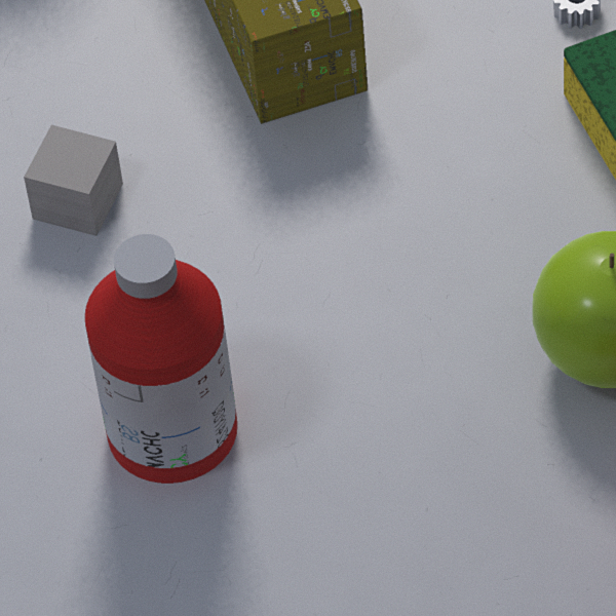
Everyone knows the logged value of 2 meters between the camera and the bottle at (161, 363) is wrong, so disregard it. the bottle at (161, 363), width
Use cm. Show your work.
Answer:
Distance ≈ 171.2 cm
Opposite edges: (93, 368), (227, 348)
Size in the image = √((227 - 93)² + (368 - 348)²) = 135 px
Focal length ≈ 3390 px
Physical size = distance × size in the image / focal length = 171.2 × 135 / 3390 = 6.8 cm
